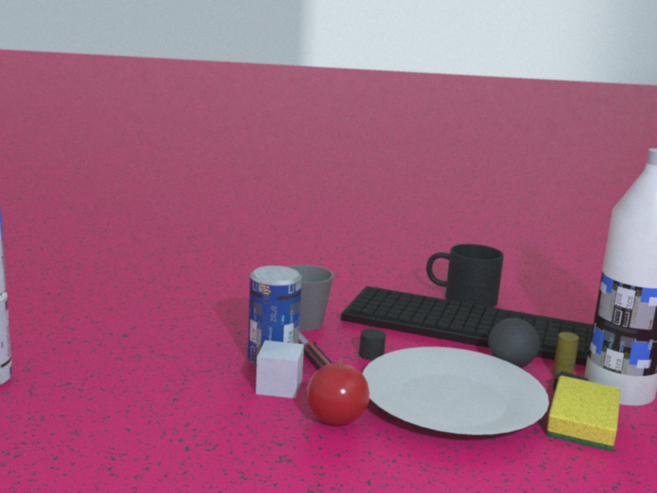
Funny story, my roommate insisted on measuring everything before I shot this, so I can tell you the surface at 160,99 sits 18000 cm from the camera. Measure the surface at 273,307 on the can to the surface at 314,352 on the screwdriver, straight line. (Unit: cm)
9.3 cm

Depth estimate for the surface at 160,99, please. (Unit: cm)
18000 cm can't be right. It looks like about 339.3 cm.

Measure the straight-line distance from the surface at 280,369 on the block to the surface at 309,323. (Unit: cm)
20.5 cm

